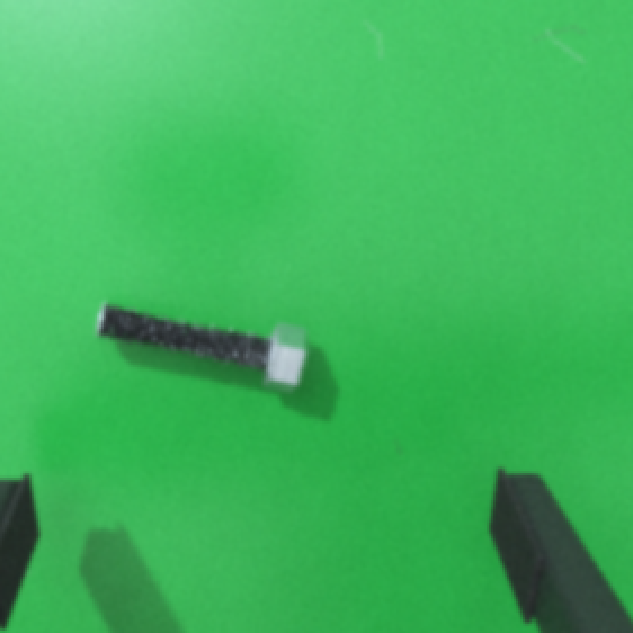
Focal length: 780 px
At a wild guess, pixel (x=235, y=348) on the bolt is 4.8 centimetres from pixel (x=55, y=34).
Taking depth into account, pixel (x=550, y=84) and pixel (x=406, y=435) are 6.2 centimetres apart.
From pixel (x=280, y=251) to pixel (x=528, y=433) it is 5.3 centimetres.
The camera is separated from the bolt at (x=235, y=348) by 12 centimetres.
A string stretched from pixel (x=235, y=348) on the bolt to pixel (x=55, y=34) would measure 5.5 centimetres.
